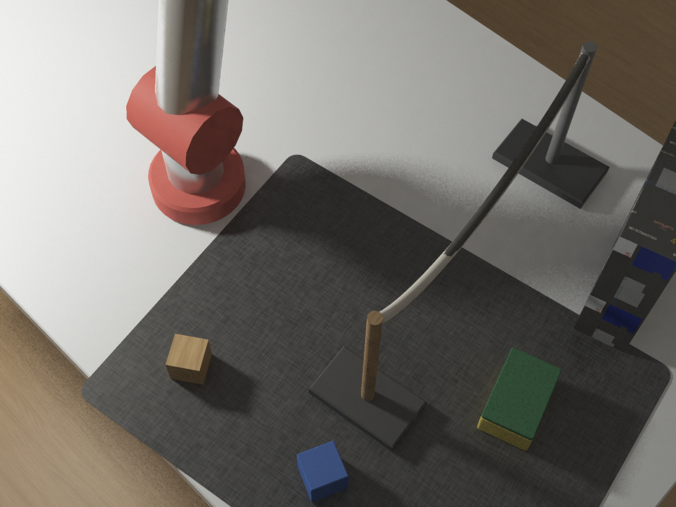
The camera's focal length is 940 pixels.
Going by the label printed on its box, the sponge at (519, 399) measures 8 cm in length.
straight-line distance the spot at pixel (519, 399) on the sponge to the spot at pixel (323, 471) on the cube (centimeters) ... 19
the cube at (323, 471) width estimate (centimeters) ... 4
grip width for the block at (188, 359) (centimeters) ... 4
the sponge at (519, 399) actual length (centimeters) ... 8
